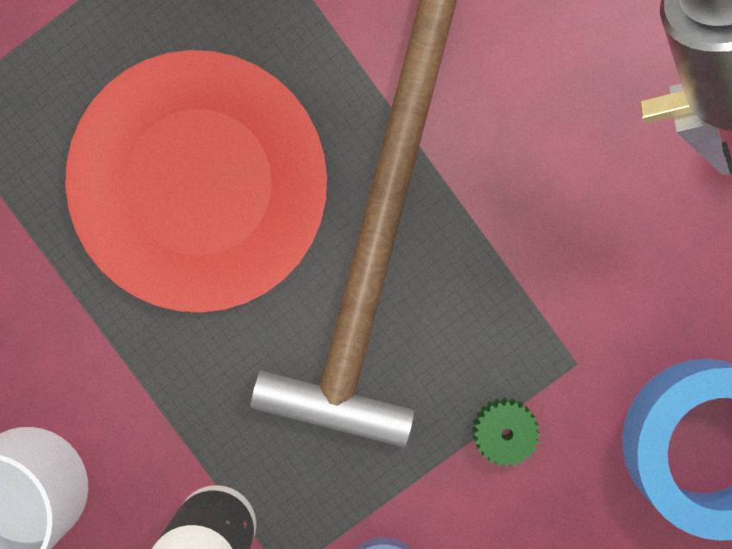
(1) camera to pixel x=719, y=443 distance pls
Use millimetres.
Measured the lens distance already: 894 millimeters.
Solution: 894
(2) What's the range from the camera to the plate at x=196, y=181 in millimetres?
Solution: 883
